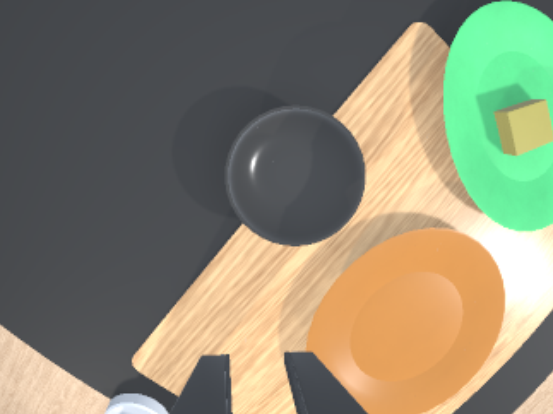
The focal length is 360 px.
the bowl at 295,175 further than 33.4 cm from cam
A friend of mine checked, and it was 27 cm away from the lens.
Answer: no
